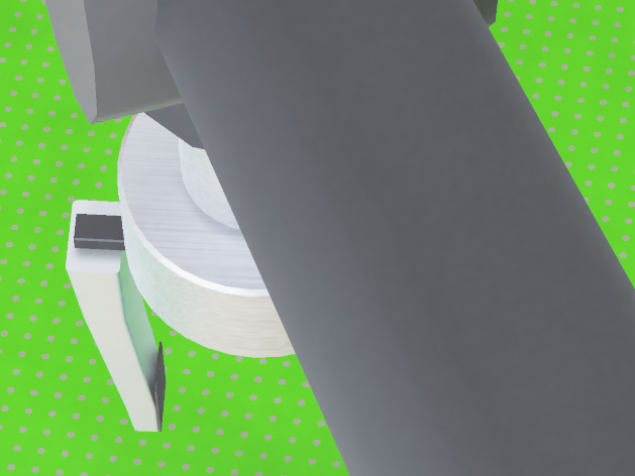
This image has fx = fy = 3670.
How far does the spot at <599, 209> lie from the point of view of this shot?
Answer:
102.5 in
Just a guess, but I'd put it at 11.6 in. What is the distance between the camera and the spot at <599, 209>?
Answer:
102.5 in
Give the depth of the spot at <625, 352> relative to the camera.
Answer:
29.3 in
